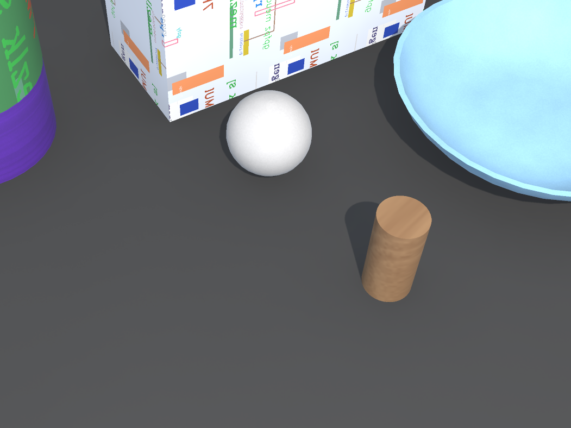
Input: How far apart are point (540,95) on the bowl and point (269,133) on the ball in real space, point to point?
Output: 162 millimeters.
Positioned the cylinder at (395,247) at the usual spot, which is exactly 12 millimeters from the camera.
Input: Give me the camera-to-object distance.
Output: That 12 millimeters doesn't fit this picture. I'd estimate 320 millimeters.
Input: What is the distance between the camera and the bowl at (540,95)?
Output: 433 millimeters.
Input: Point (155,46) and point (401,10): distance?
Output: 145 millimeters.
